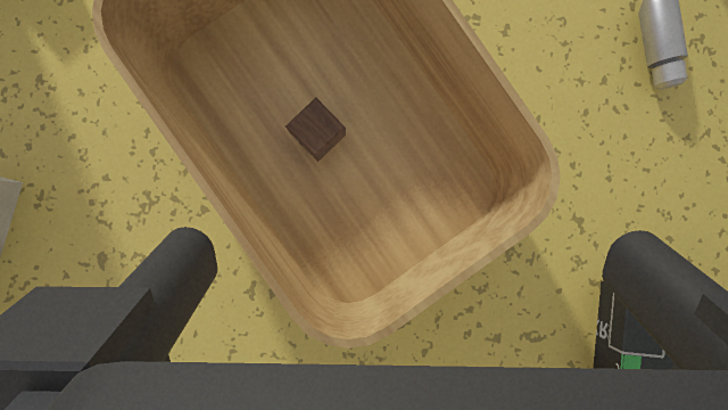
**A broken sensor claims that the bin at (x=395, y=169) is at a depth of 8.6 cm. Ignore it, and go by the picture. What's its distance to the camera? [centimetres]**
It's about 22.7 cm away.

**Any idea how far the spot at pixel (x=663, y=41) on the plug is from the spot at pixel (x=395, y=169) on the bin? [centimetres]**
It's about 16.3 cm.

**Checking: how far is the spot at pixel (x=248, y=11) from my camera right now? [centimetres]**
The depth is 22.5 cm.

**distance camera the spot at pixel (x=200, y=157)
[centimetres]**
About 17.5 cm.

